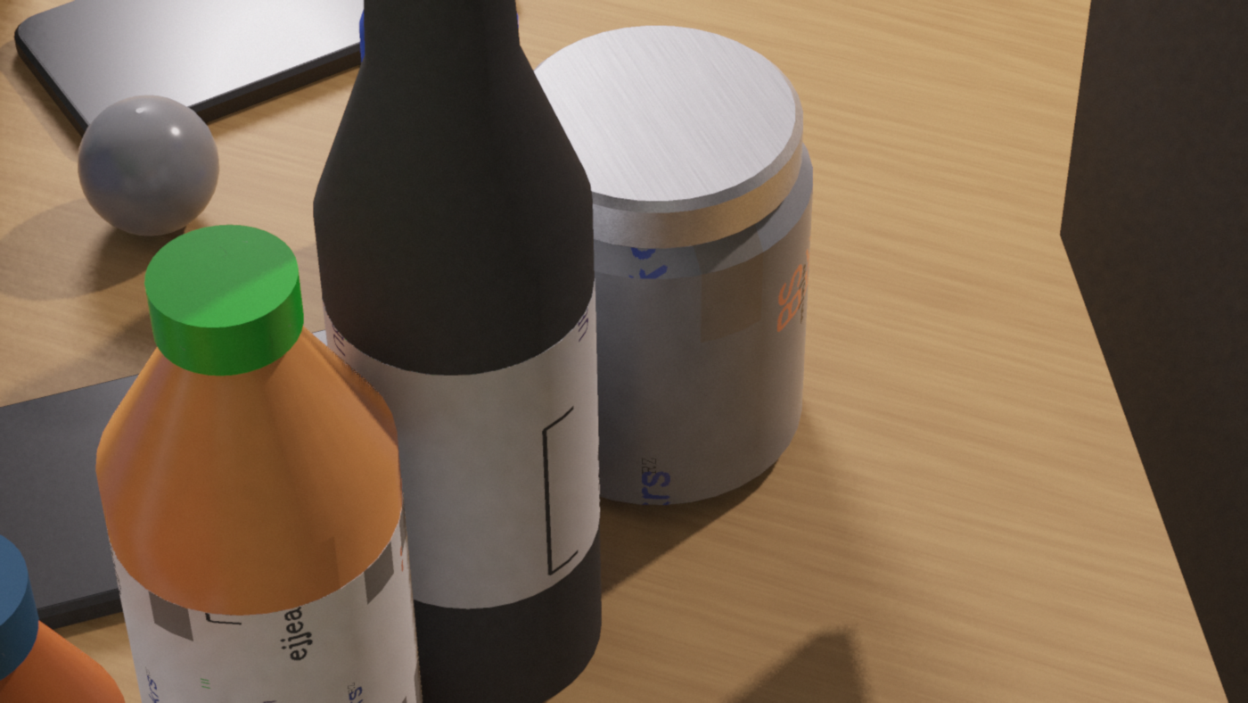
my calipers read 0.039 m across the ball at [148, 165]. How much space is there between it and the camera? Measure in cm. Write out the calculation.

True span ≈ 3.9 cm (your figure)
Endpoints: (98, 115), (198, 215)
Span in pixels = √((198 - 98)² + (215 - 115)²) = 141 px
Focal length ≈ 2780 px
Depth = focal length · true span / span in pixels = 2780 · 3.9 / 141 = 76.9 cm
